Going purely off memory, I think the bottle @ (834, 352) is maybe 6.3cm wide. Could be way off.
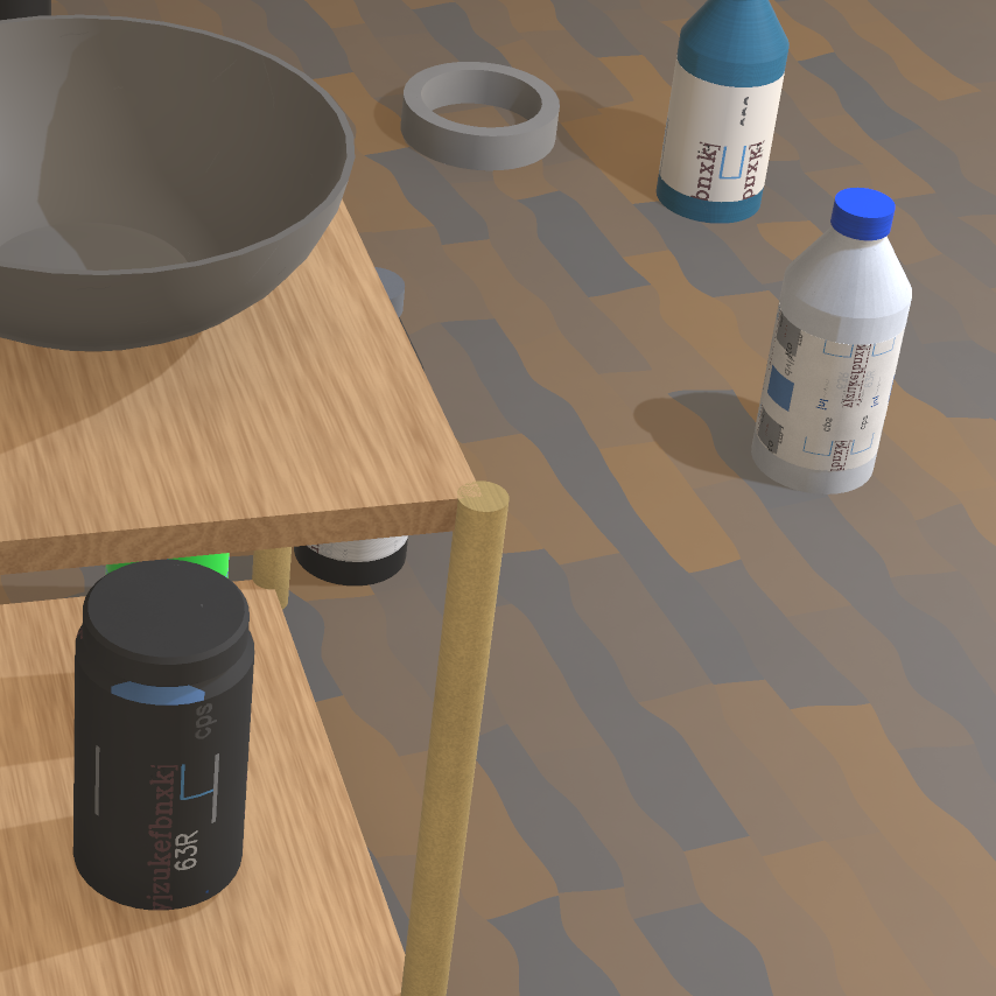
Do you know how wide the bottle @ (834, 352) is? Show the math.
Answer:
Depth ≈ 137.2 cm
Edge pixels: (775, 326), (898, 353)
Span in the image = sqrt((898 - 775)^2 + (353 - 326)^2) = 126 px
Focal length ≈ 2700 px
True span = depth * span in the image / focal length = 137.2 * 126 / 2700 = 6.4 cm
